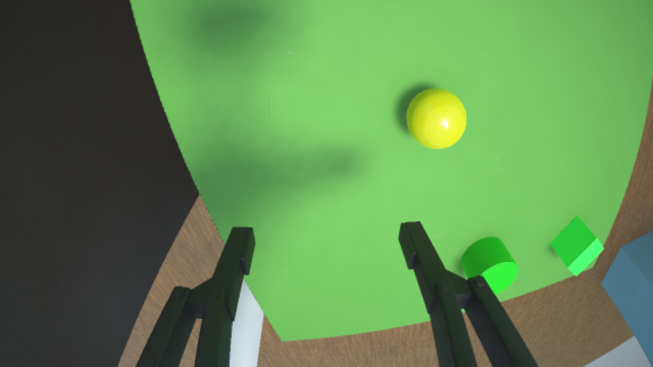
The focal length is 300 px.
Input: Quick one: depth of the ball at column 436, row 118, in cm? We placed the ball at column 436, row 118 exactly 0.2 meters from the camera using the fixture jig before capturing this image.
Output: 20 centimeters
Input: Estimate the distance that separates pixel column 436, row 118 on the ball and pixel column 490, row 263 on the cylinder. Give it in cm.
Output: 19.2 centimeters
